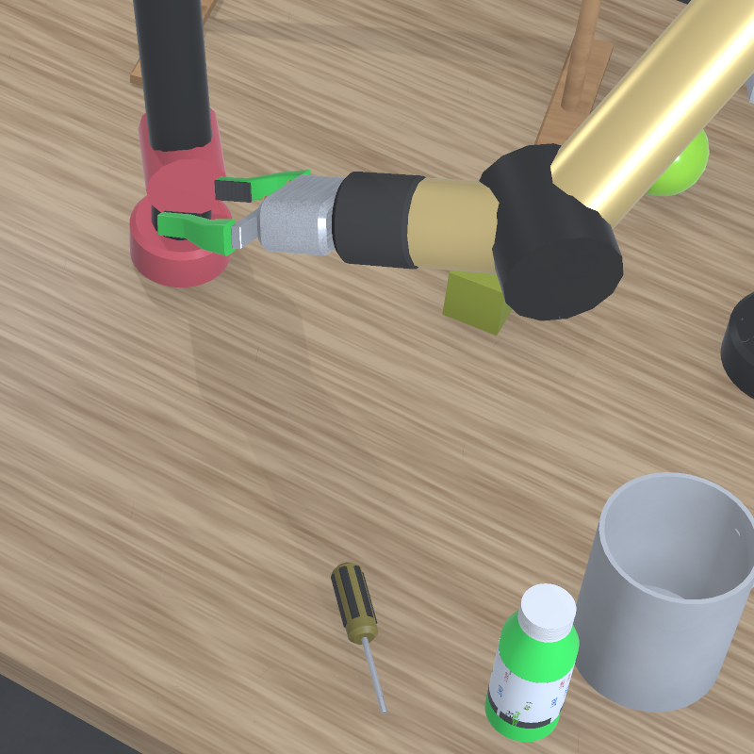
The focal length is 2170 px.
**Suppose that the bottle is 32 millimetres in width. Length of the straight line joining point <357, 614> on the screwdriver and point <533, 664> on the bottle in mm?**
97 millimetres.

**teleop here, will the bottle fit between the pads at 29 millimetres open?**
Nope.

